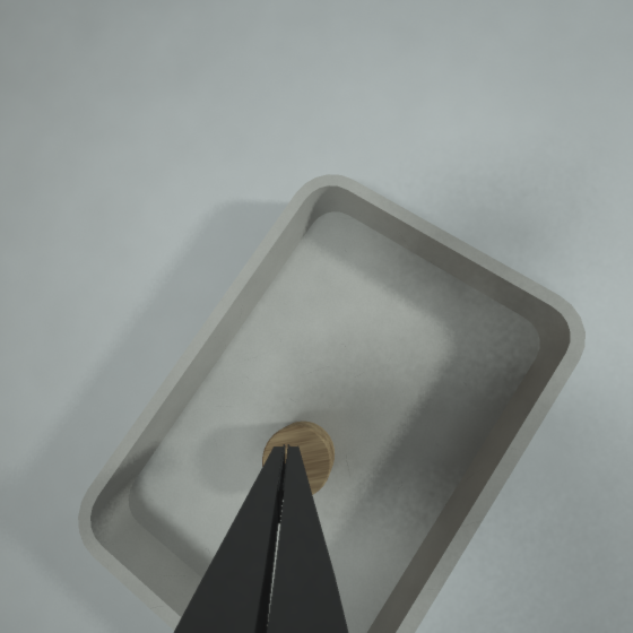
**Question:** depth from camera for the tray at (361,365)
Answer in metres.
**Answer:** Roughly 0.183 m.

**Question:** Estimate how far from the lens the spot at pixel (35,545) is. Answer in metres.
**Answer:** 0.189 m or so.

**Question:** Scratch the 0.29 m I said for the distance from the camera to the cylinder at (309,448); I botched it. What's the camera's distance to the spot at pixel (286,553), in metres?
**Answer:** 0.09 m.

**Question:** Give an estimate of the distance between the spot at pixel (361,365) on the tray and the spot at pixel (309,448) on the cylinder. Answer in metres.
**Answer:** The distance is about 0.045 m.

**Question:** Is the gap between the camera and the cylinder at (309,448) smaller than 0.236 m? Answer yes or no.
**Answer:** Yes.

